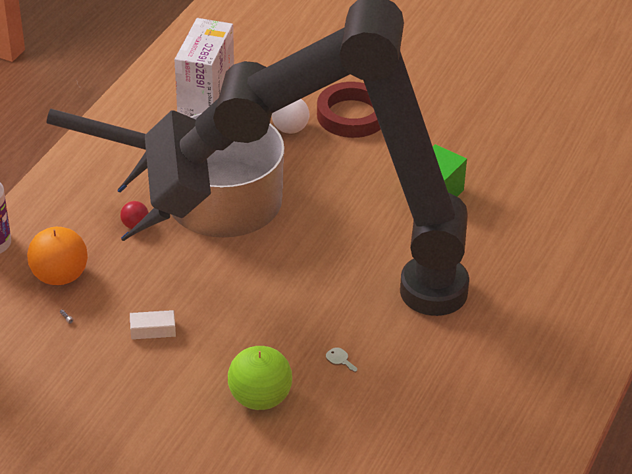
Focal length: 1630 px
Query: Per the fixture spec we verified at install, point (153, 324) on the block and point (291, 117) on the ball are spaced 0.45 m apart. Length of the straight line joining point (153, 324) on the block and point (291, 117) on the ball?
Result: 0.45 m
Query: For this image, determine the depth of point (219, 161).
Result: About 2.4 m
